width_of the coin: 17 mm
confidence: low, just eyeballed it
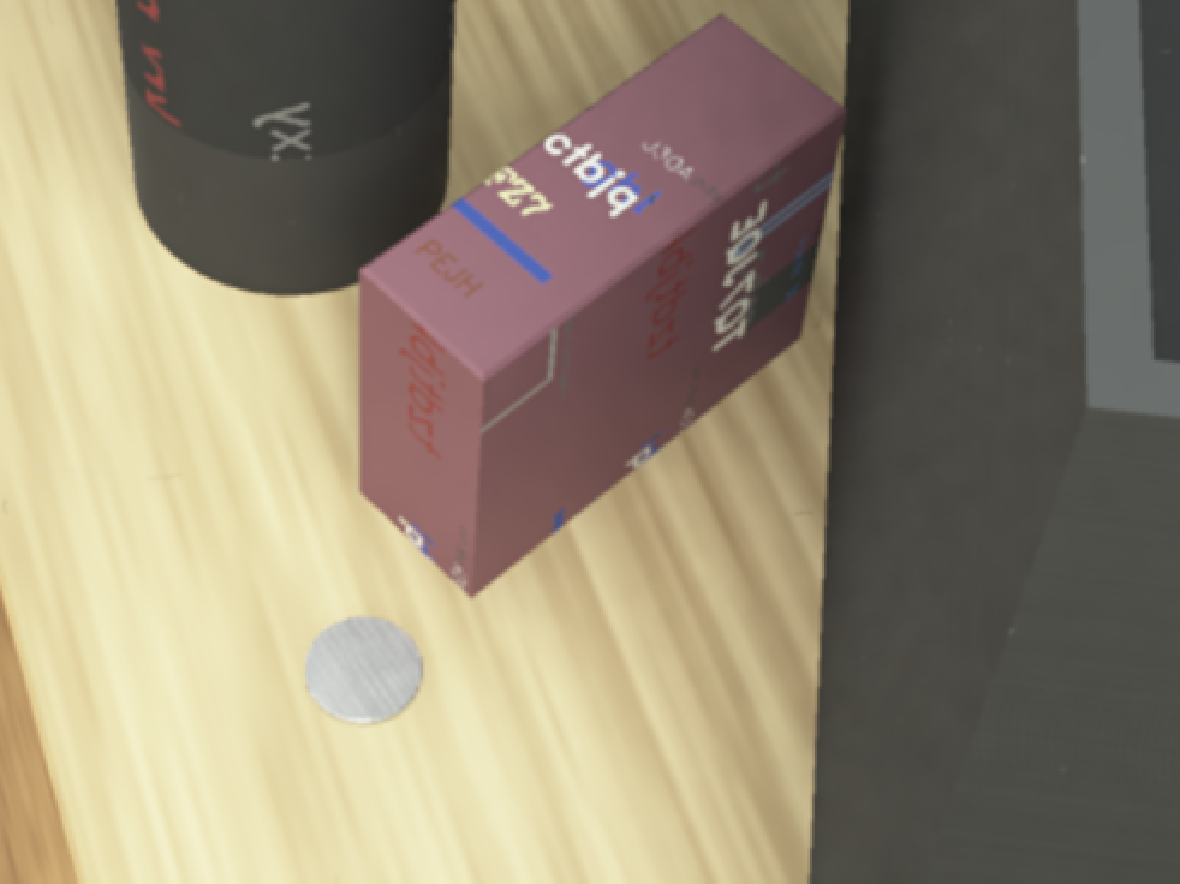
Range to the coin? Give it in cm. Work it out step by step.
Actual size ≈ 2.0 cm
Edges: (304, 671), (421, 671)
Apparent size = 421 - 304 = 117 px
Focal length ≈ 2870 px
Depth = focal length · actual size / apparent size = 2870 · 2.0 / 117 = 49.1 cm
